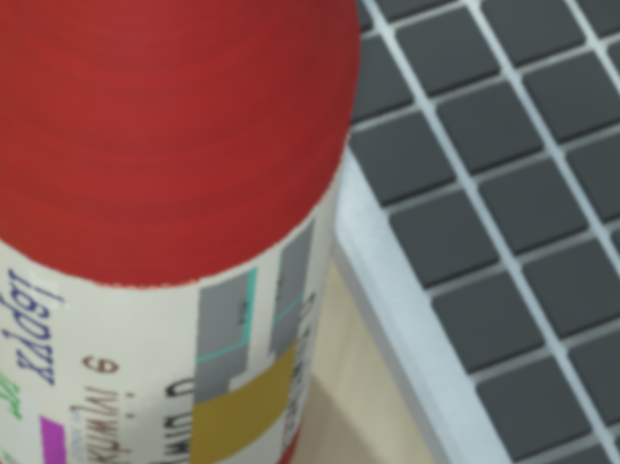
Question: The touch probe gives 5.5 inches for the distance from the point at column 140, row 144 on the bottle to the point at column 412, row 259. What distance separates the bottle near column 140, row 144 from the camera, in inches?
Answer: 11.8

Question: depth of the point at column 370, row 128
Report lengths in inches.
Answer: 17.5

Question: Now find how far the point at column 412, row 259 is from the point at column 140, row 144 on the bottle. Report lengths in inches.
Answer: 5.5

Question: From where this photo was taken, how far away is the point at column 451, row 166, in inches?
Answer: 17.4

